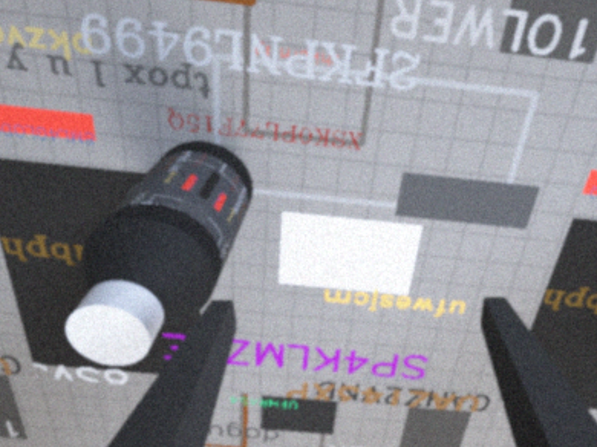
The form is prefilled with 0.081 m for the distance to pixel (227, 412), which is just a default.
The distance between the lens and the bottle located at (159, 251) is 0.194 m.
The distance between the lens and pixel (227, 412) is 0.396 m.
